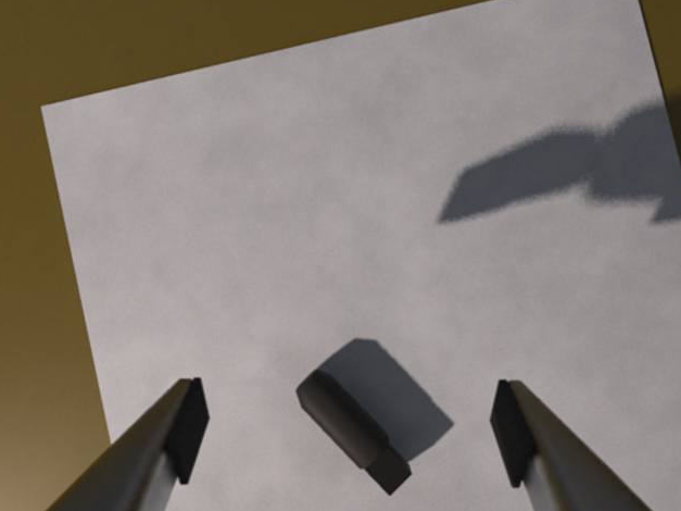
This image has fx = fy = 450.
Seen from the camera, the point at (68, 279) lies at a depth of 200 millimeters.
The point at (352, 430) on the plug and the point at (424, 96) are 142 millimeters apart.
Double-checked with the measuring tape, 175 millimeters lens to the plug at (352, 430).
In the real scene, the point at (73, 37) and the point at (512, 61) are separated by 195 millimeters, point to point.
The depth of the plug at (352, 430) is 175 millimeters.
